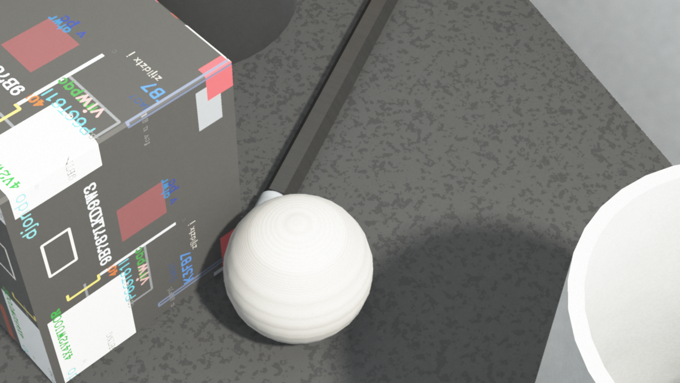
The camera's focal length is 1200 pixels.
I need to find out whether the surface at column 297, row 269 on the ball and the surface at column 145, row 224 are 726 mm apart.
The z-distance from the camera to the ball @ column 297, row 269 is 300 mm.
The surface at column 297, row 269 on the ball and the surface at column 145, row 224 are 40 mm apart.
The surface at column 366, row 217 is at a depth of 356 mm.
